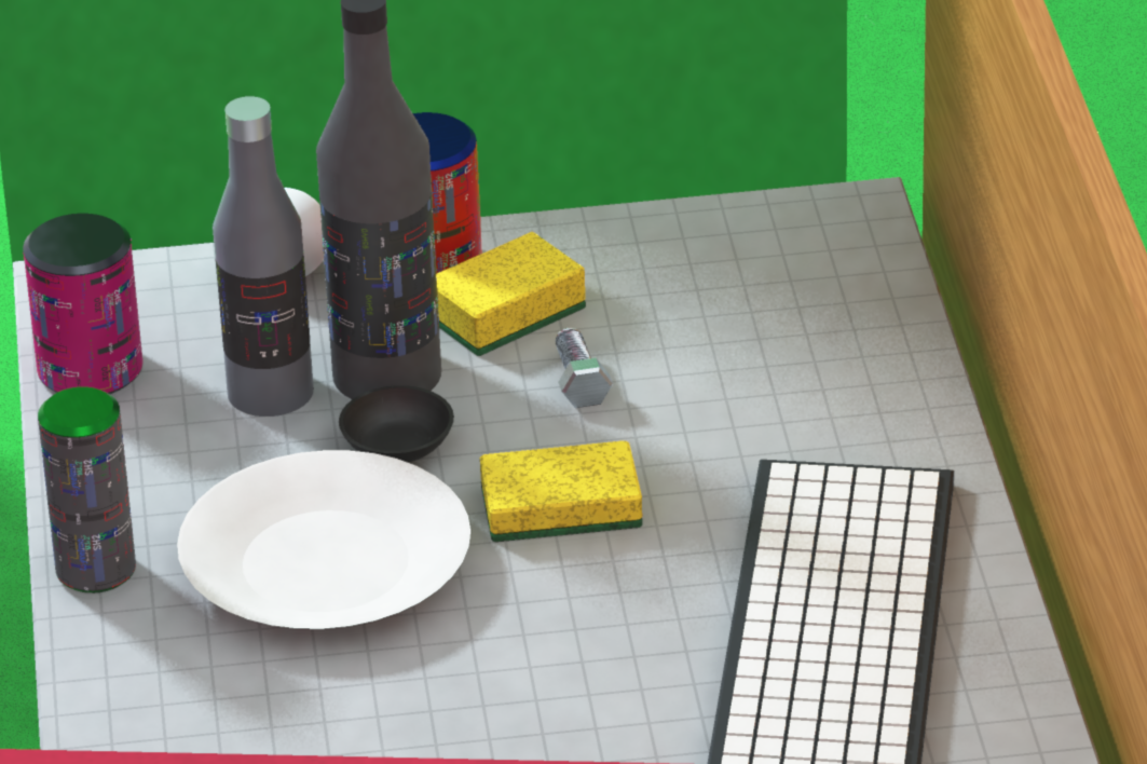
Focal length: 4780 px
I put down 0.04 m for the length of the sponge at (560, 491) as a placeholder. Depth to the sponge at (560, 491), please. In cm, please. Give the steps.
Actual size ≈ 10.3 cm
Edges: (483, 498), (638, 483)
Size in the image = √((638 − 483)² + (498 − 483)²) = 156 px
Depth = focal length × actual size / size in the image = 4780 × 10.3 / 156 = 315.6 cm
